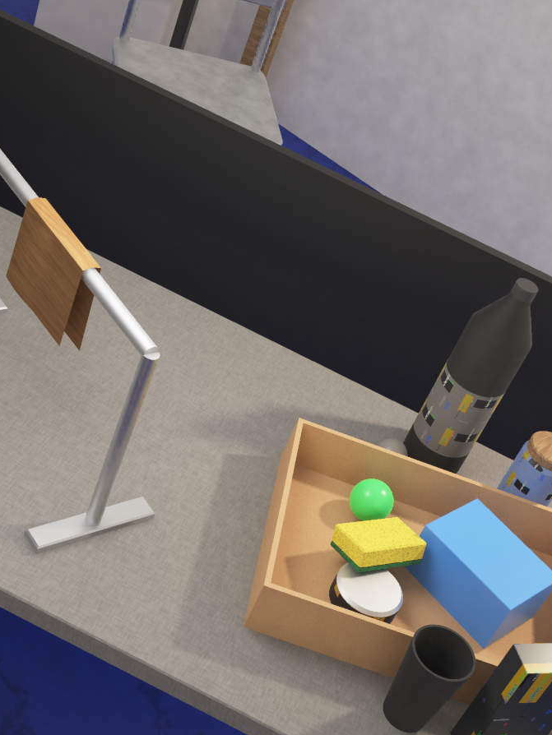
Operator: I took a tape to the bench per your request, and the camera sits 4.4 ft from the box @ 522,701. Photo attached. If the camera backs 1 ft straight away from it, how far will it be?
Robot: 5.4 ft
